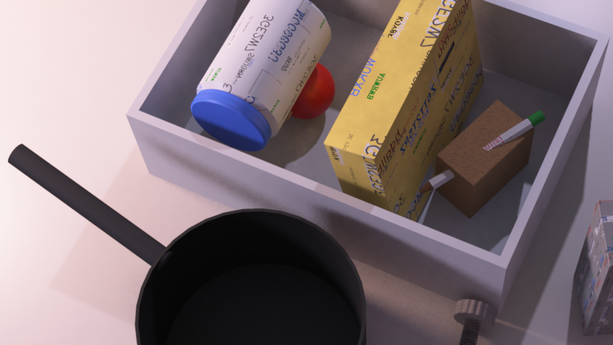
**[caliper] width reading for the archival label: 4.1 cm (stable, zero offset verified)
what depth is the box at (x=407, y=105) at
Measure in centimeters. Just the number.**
109.2

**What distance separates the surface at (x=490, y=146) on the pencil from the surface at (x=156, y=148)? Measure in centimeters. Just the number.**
31.9

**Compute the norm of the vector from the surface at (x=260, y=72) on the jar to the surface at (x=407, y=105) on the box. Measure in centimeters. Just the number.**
14.2

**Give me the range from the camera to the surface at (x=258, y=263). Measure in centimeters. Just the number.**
120.1

